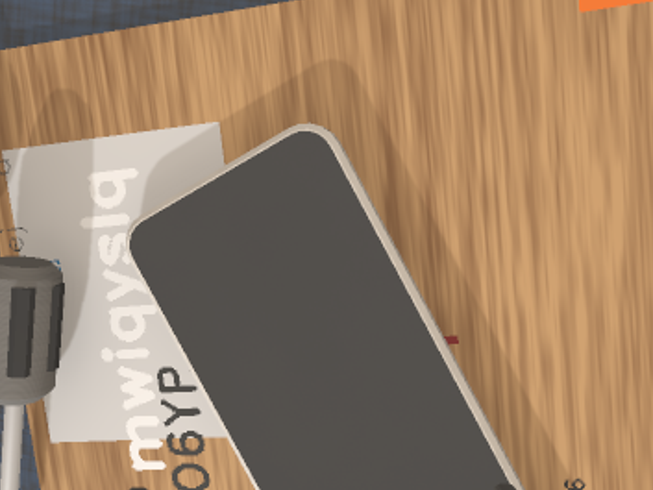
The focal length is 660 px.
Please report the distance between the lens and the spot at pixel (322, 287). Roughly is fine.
7 inches
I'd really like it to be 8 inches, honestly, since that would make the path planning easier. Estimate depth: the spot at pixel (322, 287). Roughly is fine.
7 inches
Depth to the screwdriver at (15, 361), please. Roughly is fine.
7 inches
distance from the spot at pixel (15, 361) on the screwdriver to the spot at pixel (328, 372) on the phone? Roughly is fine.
3 inches
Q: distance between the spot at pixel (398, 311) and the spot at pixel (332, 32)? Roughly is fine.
3 inches
